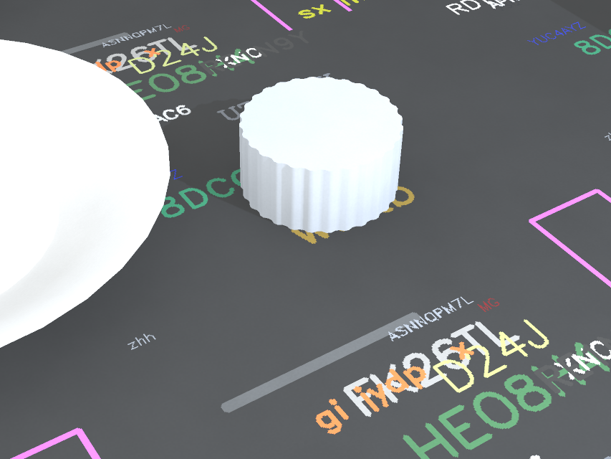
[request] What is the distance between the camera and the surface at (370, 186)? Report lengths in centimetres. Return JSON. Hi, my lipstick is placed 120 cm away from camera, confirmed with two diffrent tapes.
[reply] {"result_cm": 37.6}
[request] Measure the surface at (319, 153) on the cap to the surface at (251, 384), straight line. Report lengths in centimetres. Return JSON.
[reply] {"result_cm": 8.7}
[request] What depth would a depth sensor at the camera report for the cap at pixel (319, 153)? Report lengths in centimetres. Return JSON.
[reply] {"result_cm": 37}
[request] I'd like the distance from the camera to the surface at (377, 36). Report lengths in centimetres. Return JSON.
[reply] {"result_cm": 48.4}
